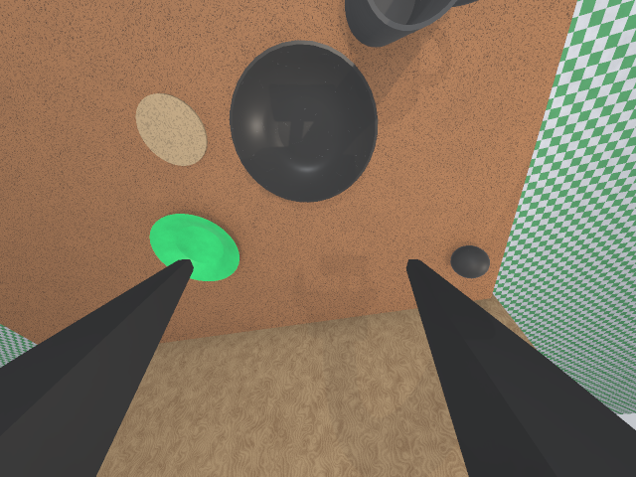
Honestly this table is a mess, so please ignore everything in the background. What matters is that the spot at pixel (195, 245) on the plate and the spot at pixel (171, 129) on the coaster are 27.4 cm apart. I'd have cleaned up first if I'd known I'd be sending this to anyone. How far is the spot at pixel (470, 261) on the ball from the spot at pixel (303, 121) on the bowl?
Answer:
46.8 cm
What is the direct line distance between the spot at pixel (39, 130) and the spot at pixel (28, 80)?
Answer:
8.6 cm
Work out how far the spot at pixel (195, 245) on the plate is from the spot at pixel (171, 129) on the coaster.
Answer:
27.4 cm
